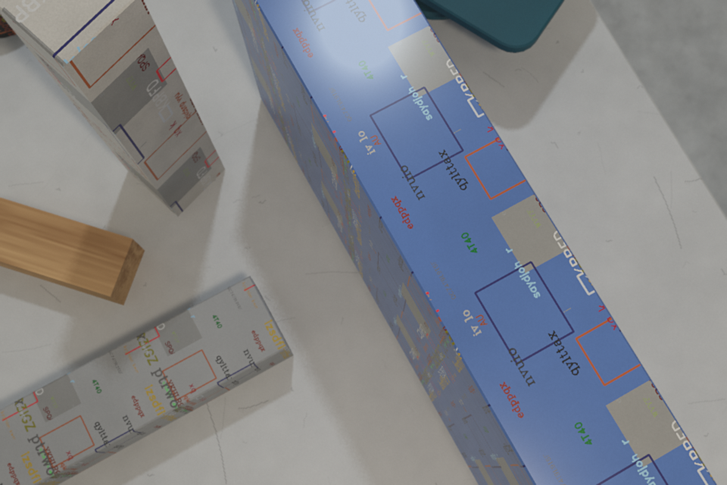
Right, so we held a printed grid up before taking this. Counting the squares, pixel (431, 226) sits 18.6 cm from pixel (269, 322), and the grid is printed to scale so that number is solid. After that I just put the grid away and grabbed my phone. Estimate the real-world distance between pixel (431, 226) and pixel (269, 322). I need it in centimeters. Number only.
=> 18.6
